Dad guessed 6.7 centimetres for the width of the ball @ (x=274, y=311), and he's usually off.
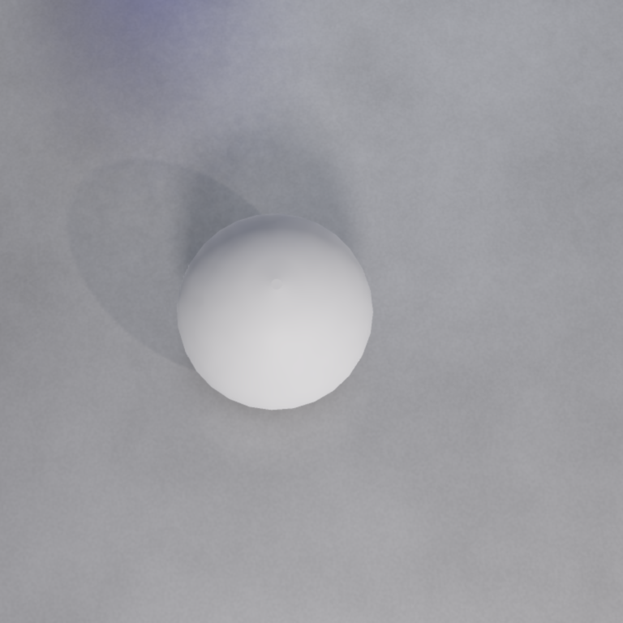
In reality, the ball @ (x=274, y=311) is 4.1 centimetres wide.
